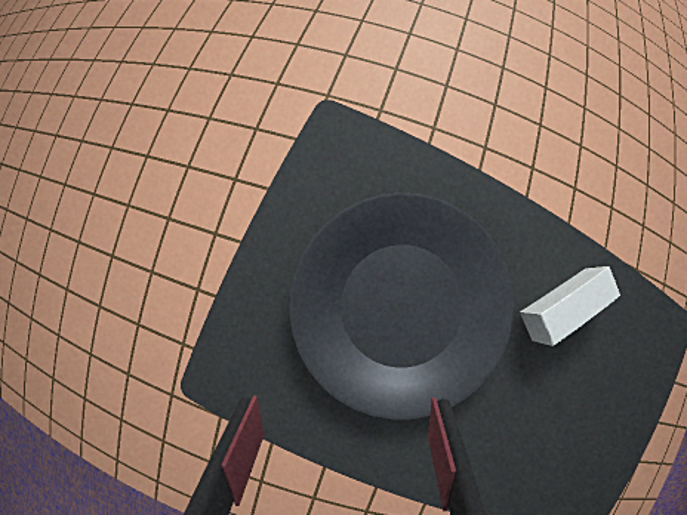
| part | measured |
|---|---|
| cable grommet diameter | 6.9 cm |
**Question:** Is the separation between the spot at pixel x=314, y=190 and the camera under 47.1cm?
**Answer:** yep

